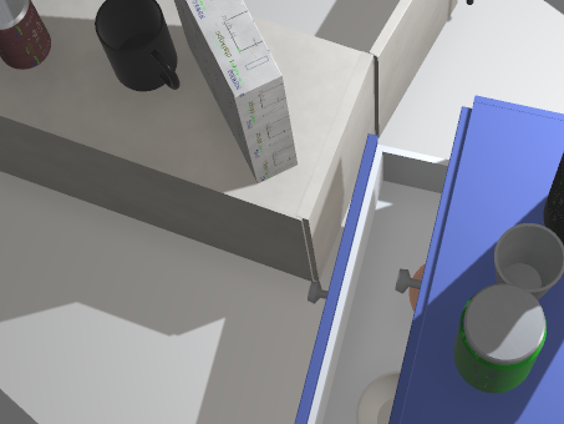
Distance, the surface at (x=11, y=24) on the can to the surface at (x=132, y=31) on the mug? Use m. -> 0.16
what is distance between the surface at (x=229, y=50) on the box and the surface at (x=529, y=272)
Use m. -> 0.39
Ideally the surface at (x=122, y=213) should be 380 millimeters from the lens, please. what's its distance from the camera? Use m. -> 1.92
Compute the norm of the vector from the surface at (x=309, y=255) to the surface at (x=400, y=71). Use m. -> 0.29
